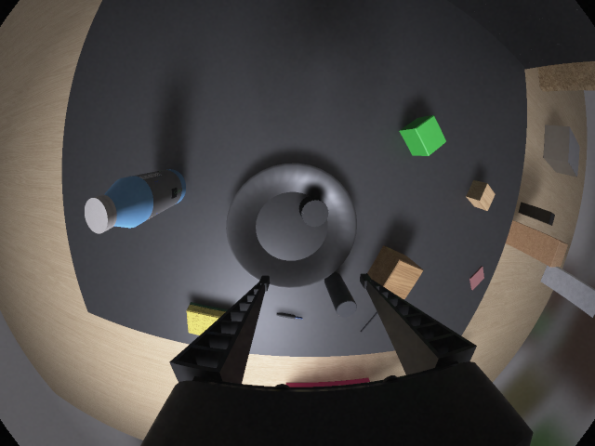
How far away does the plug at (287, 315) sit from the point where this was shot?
~0.35 meters
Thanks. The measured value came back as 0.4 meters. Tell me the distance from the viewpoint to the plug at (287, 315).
0.4 meters
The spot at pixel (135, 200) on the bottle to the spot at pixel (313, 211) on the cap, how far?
~0.23 meters
